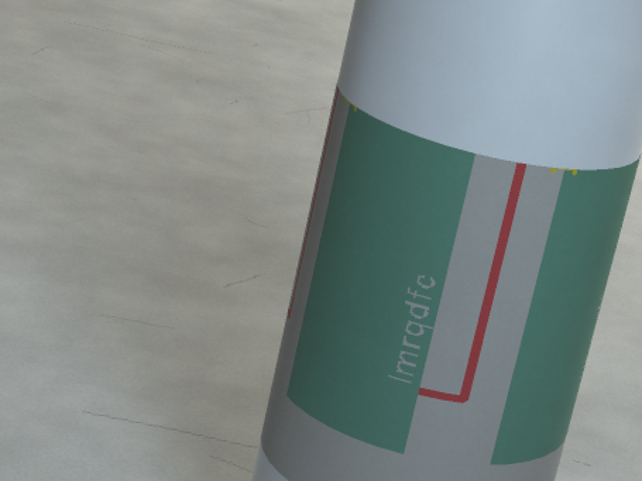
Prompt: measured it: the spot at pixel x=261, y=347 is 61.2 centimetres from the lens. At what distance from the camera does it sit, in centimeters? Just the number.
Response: 61.2

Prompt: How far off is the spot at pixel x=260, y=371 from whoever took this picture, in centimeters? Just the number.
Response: 59.4

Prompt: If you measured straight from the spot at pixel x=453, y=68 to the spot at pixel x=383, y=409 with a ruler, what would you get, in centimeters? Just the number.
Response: 7.1

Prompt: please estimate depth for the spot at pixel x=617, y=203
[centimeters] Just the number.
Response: 41.1

